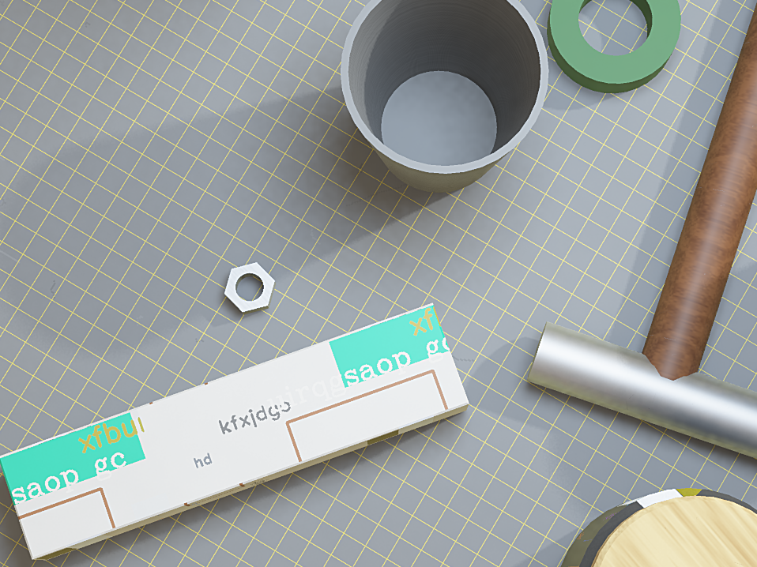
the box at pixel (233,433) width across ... 4.7 centimeters
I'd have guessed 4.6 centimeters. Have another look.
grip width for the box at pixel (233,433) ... 4.7 centimeters
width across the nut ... 2.3 centimeters
